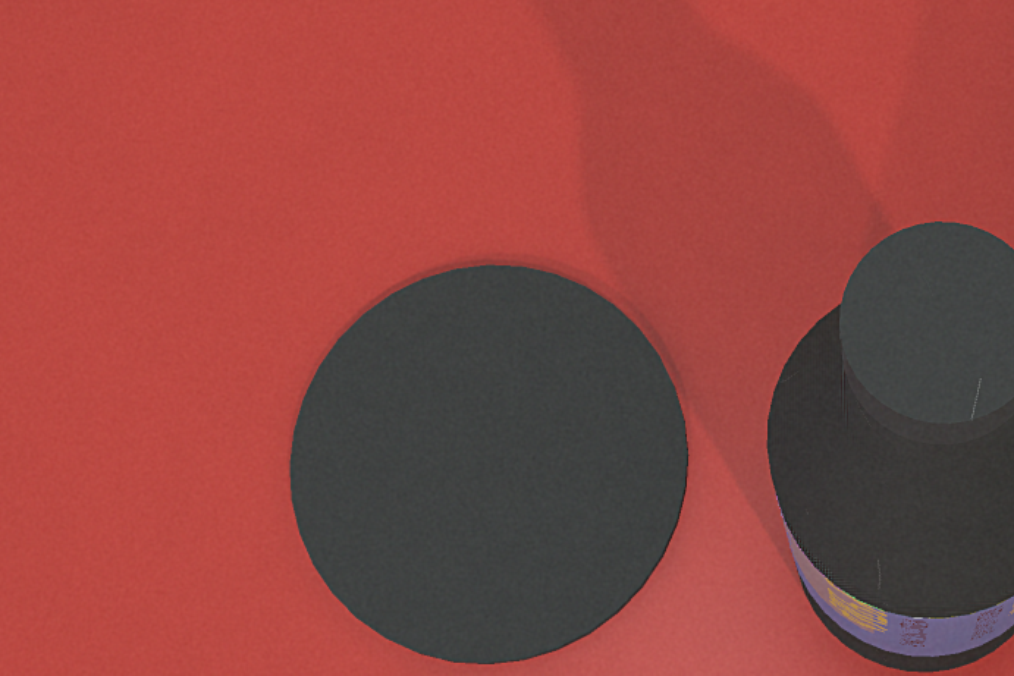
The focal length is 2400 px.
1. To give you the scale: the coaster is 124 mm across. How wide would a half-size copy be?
That would be 62 mm.
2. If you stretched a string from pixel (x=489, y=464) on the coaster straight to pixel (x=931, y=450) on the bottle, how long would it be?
The straight-line distance between pixel (x=489, y=464) on the coaster and pixel (x=931, y=450) on the bottle is 296 mm.
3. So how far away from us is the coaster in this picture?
The coaster is at a depth of 745 mm.
